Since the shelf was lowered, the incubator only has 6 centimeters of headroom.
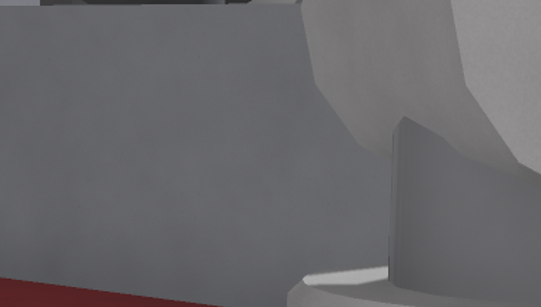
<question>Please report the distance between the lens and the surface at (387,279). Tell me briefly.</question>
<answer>The camera is separated from the surface at (387,279) by 45 centimeters.</answer>
